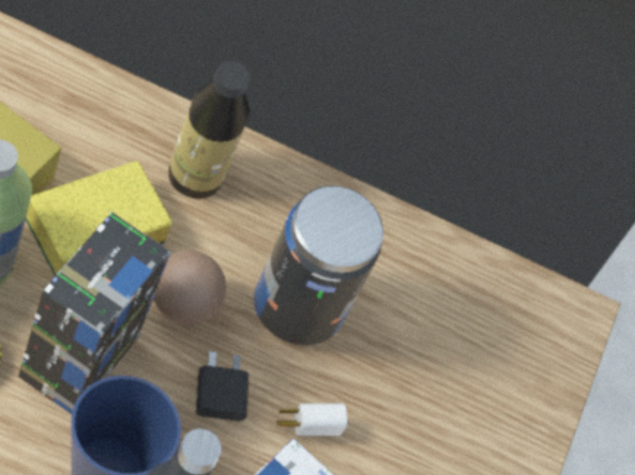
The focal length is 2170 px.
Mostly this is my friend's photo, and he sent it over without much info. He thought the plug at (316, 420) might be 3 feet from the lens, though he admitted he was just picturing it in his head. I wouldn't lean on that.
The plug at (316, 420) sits 6 feet from the camera.
